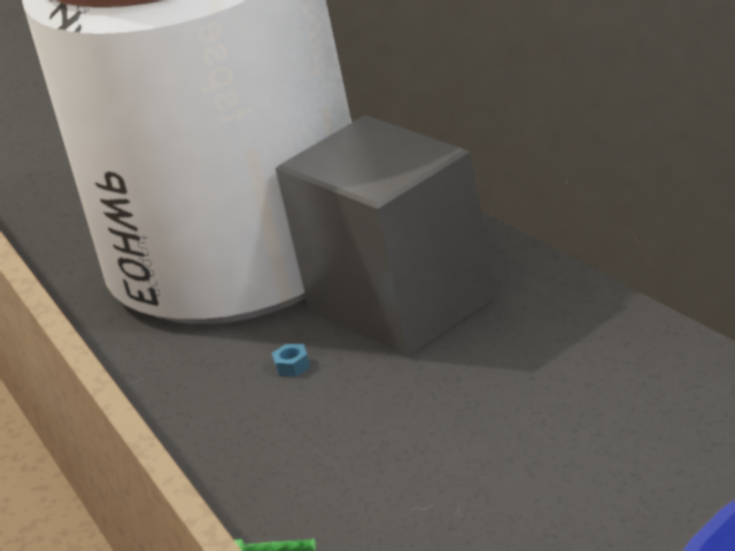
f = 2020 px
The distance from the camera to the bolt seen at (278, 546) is 52.5 centimeters.
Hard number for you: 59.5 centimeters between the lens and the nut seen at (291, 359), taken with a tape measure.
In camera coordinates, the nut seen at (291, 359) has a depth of 59.5 centimeters.
